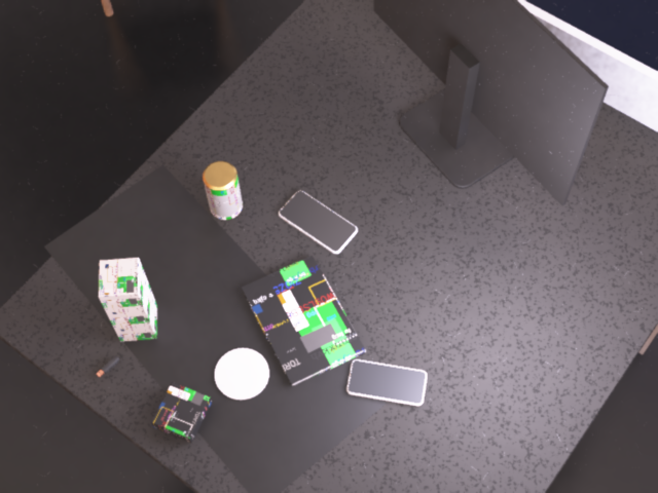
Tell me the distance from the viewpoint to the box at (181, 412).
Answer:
6.1 feet
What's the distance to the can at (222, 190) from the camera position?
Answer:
6.4 feet
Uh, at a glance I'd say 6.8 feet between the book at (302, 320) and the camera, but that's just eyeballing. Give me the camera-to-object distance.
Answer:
6.4 feet
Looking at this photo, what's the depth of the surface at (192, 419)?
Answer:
6 feet
